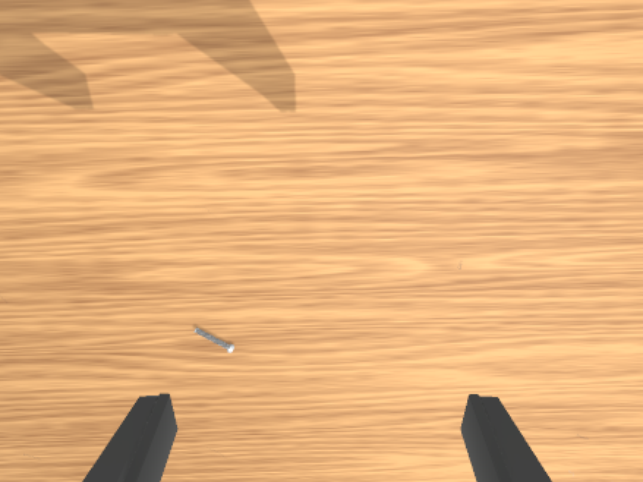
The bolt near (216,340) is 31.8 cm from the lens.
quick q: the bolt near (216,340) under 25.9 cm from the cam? no
